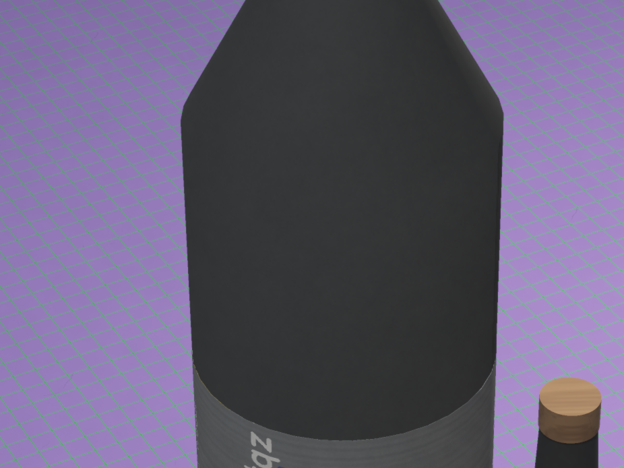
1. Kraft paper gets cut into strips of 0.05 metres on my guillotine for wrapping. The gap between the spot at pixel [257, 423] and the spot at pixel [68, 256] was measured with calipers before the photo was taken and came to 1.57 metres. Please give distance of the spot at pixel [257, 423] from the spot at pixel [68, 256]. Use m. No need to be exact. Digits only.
1.57
